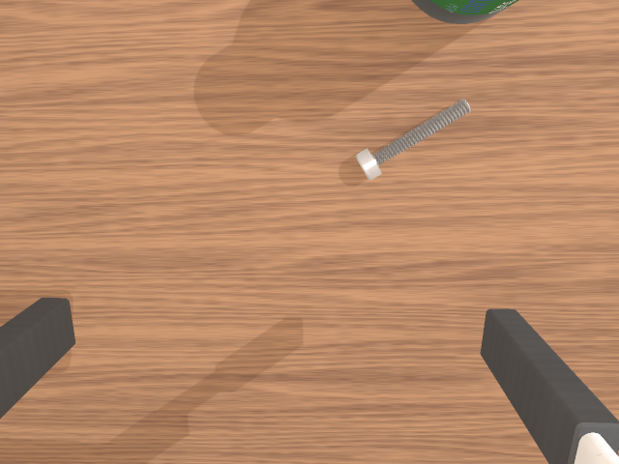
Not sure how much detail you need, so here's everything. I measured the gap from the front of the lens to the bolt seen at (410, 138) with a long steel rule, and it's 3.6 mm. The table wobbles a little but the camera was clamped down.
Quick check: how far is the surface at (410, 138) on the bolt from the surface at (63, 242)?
152 mm
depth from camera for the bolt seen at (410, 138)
Roughly 167 mm. The 3.6 mm figure must have the wrong number or unit.
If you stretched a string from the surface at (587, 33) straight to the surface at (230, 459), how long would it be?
237 mm
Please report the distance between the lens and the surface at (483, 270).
187 mm
